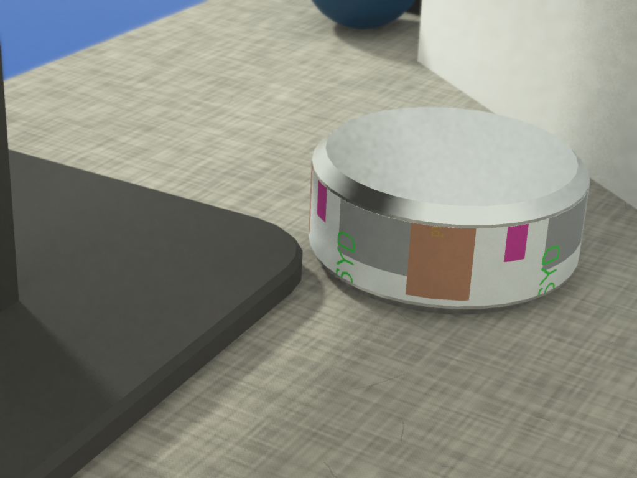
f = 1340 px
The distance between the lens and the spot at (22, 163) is 45.1 cm.
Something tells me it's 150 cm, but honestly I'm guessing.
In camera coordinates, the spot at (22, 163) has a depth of 45.1 cm.
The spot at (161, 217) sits 41.8 cm from the camera.
